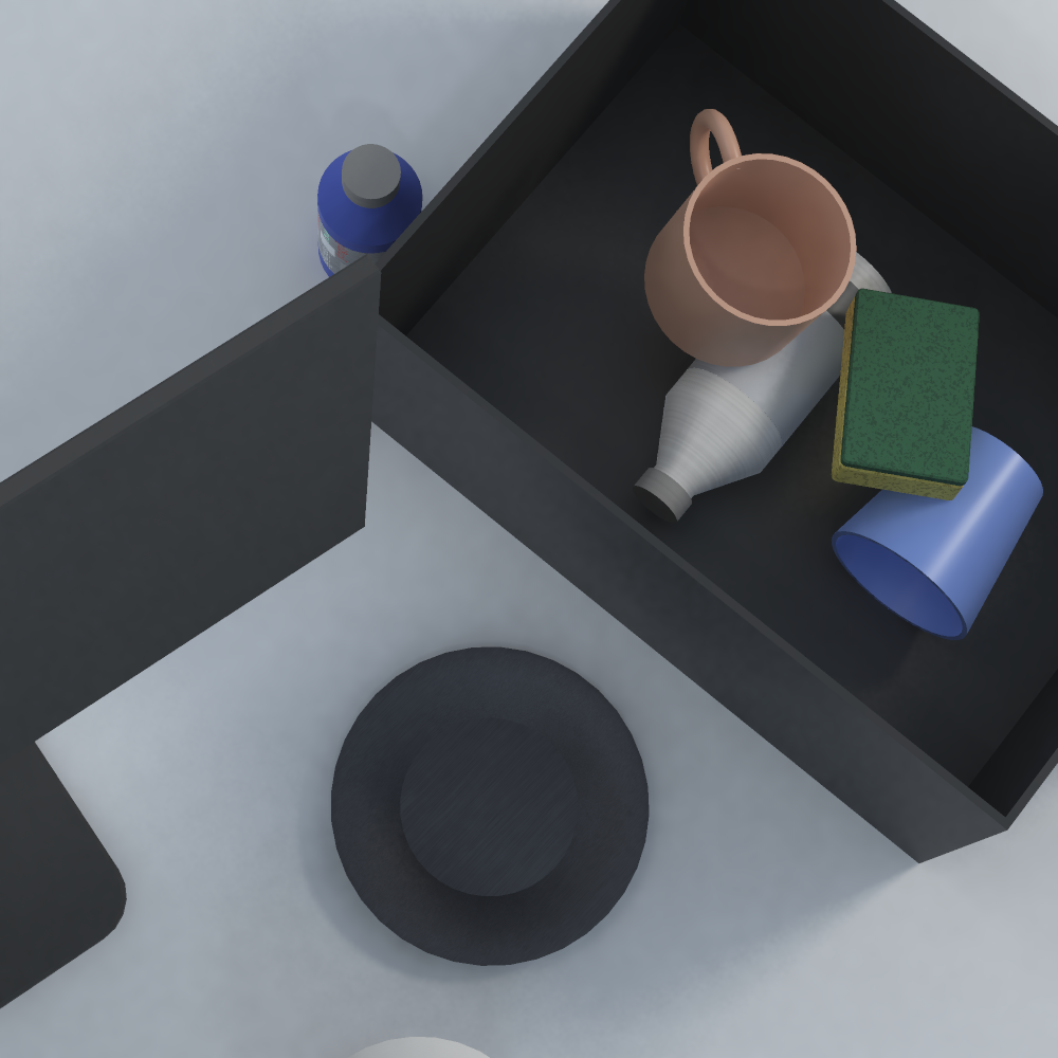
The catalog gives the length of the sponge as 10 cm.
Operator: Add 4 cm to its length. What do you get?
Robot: 14 cm
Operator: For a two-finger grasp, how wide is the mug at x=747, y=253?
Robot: roughly 9 cm
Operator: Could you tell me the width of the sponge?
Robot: roughly 7 cm
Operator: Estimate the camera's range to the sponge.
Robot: roughly 117 cm
